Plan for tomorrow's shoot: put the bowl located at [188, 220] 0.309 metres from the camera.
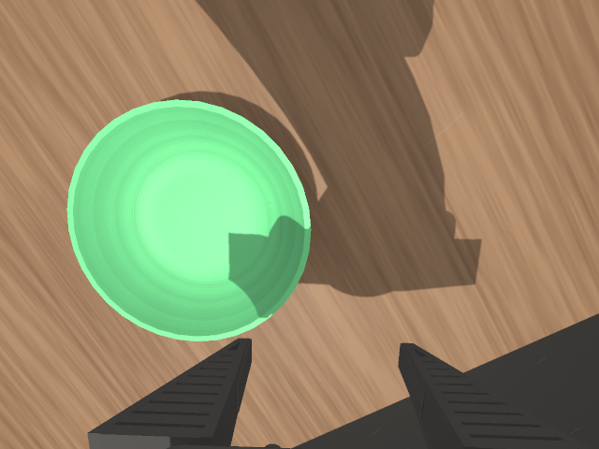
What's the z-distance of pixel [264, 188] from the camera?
0.186 metres
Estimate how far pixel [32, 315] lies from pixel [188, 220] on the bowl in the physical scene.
0.126 metres
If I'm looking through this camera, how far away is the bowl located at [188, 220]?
0.196 metres
